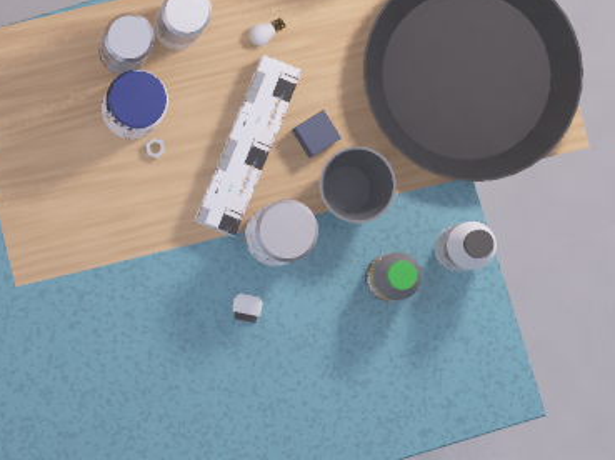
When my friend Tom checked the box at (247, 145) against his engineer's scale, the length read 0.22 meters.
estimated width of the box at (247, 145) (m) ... 0.05
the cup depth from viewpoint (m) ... 3.36
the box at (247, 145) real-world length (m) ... 0.22
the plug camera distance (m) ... 3.33
